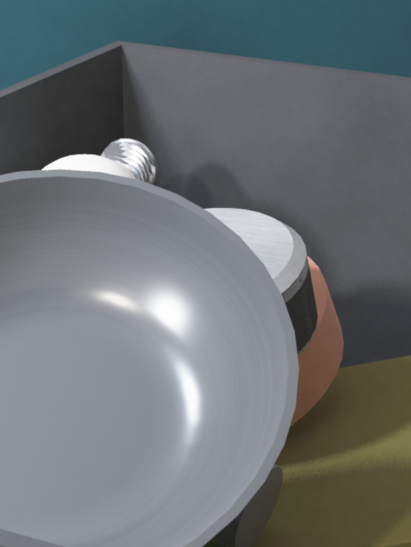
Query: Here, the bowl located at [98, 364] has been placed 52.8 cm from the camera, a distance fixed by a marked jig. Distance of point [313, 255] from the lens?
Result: 76.6 cm
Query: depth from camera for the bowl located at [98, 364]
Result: 52.8 cm
